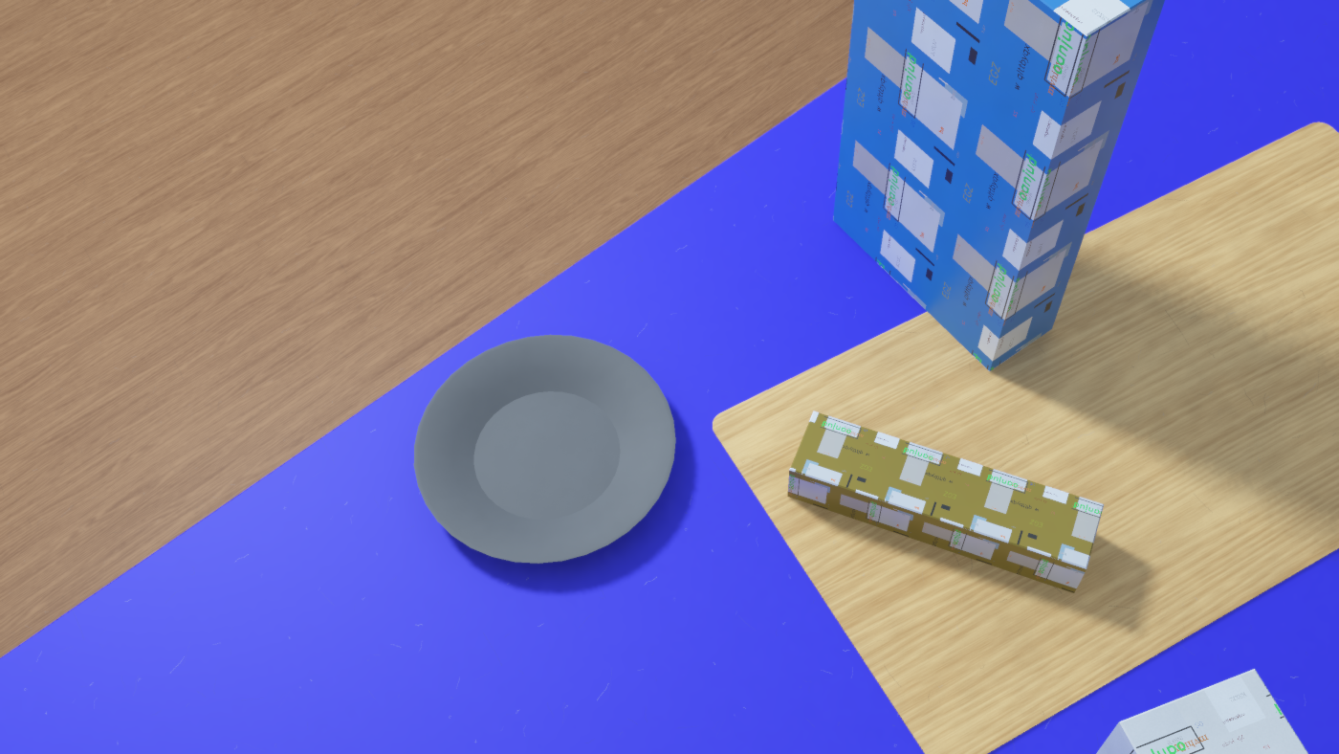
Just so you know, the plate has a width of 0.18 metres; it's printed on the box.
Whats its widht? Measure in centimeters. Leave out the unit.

18

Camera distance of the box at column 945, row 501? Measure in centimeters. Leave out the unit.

89

